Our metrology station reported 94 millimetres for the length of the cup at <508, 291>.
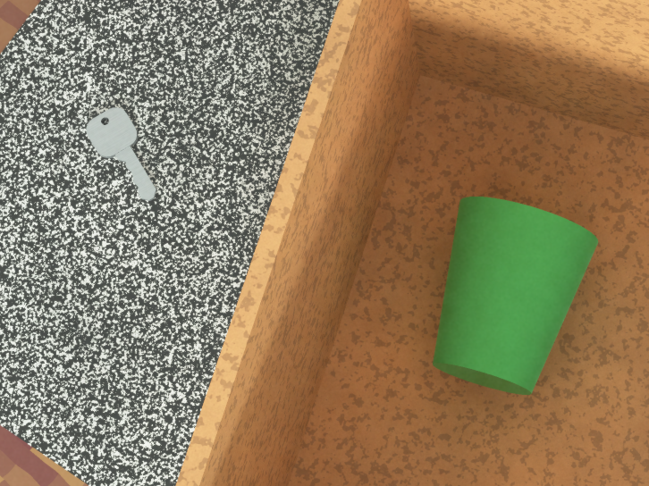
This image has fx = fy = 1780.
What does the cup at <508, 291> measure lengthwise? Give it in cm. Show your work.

True span = 9.4 cm (given)
There's nothing to calculate: the length is 9.4 cm.
